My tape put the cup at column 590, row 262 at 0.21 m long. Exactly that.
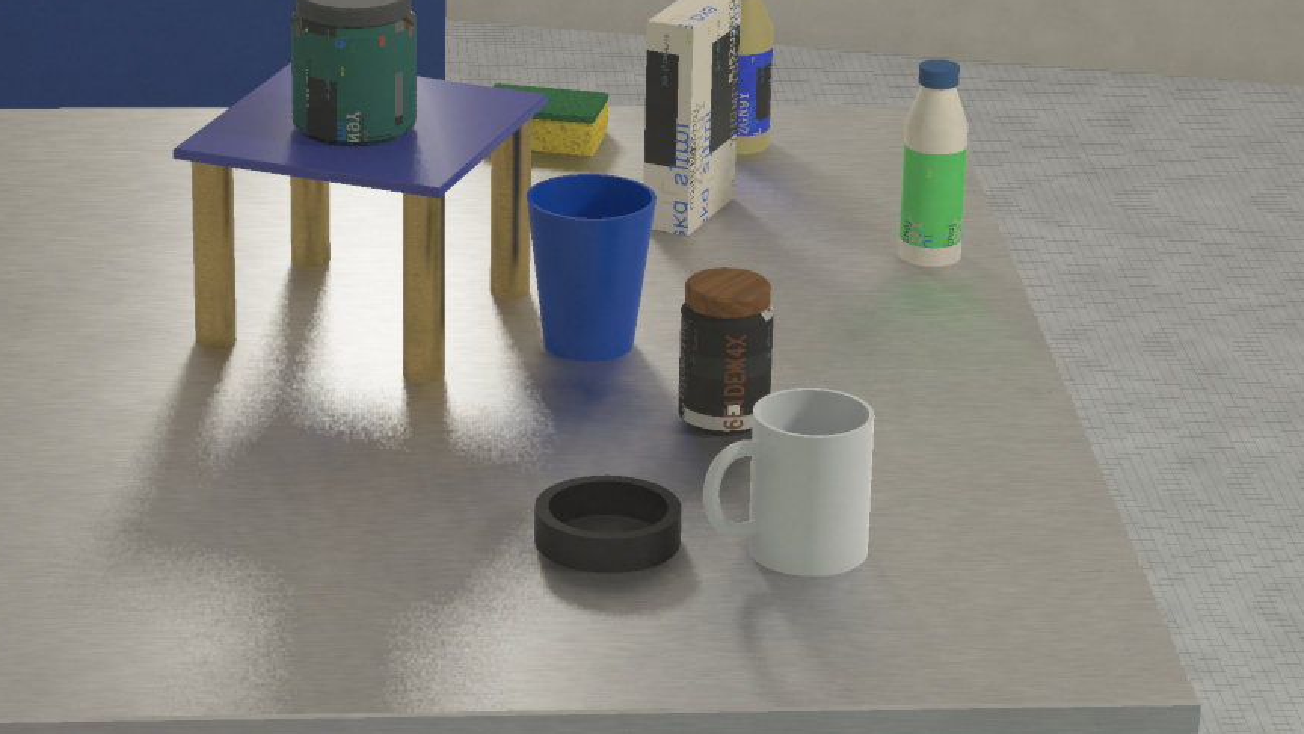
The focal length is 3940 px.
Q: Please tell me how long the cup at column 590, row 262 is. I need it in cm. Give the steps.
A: Real span = 21.0 cm (as stated)
So the length is 21.0 cm.
